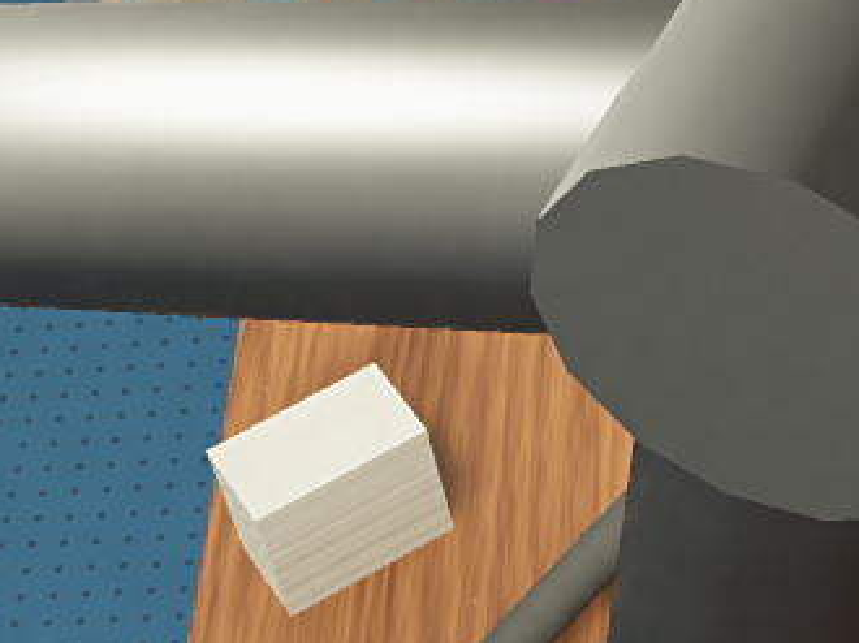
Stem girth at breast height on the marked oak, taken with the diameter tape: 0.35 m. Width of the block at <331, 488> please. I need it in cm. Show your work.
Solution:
Depth ~ 122.1 cm
Edge pixels: (242, 537), (428, 438)
Span in the image = sqrt((428 - 242)**2 + (537 - 438)**2) = 211 px
Focal length ~ 2640 px
True span = depth * span in the image / focal length = 122.1 * 211 / 2640 = 9.8 cm
